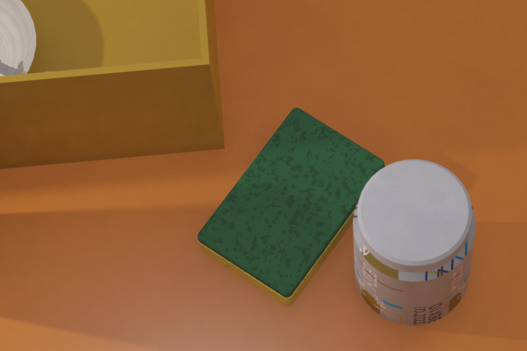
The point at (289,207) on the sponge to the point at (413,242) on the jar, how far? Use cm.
Approximately 11.9 cm.
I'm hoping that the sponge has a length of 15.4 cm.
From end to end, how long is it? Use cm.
Probably 10.6 cm.
